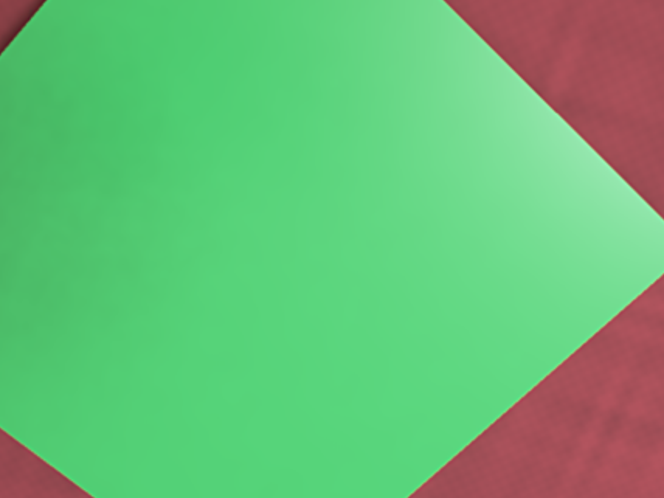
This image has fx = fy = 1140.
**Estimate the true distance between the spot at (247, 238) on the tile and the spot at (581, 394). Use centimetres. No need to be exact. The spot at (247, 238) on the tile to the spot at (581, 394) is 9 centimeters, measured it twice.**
The stated value is 9 centimeters.

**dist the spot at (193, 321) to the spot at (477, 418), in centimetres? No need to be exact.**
7 centimeters

